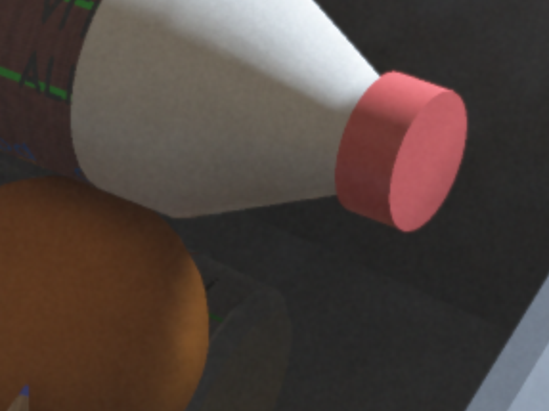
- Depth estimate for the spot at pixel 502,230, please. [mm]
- 779 millimetres
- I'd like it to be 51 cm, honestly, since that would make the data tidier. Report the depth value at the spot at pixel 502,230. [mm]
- 779 millimetres
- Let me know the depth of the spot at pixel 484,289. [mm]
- 806 millimetres
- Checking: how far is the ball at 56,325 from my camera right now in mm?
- 615 millimetres
